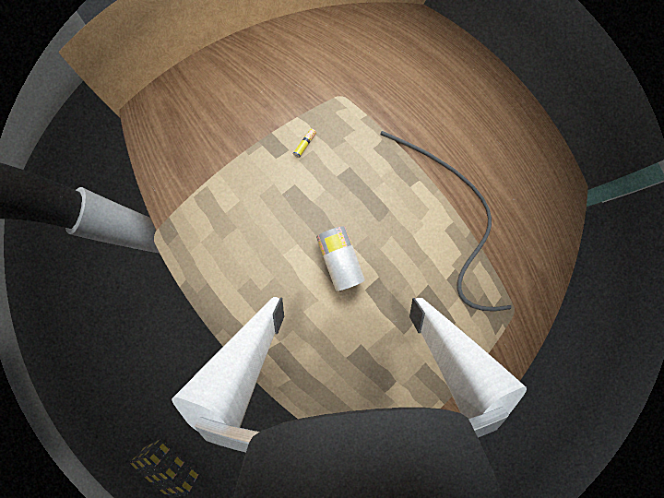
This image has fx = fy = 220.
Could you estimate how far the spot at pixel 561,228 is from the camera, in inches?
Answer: approx. 12 inches
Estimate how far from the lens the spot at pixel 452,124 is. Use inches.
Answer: approx. 12 inches
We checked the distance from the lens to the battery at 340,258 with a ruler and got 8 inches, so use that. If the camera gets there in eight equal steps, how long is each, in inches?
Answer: 1 inch
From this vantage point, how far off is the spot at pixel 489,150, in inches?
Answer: approx. 11 inches
